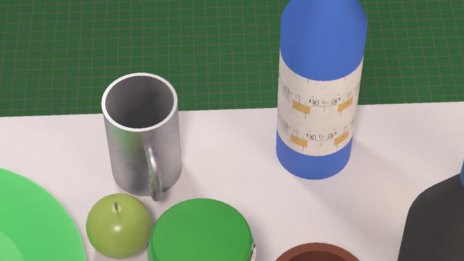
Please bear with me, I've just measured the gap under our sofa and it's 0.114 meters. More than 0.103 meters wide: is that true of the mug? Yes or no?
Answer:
no
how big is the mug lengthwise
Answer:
About 0.122 meters, I think.
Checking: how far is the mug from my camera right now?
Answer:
Estimated at 1.049 meters.
